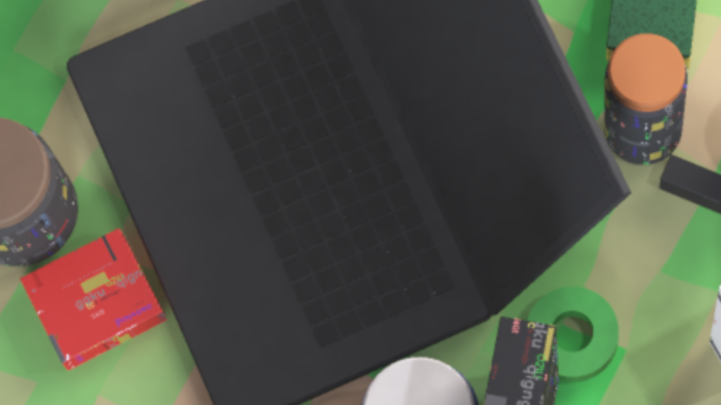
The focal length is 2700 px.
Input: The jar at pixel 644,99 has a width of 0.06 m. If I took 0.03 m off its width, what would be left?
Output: 0.03 m
